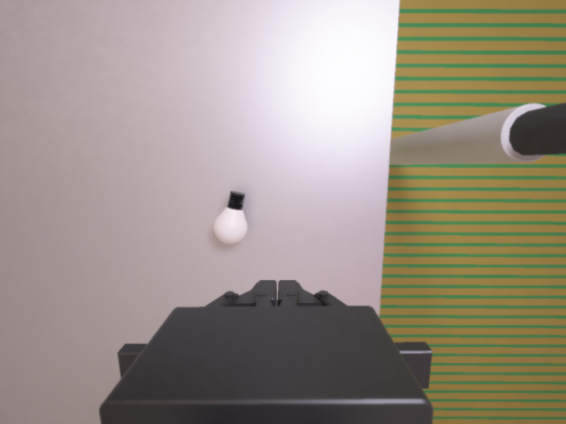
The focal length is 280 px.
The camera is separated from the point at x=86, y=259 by 485 mm.
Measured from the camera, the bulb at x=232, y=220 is 425 mm away.
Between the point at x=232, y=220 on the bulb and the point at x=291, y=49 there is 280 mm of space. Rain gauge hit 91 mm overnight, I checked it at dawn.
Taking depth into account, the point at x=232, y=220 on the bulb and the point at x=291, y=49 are 280 mm apart.
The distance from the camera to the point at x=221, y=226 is 420 mm.
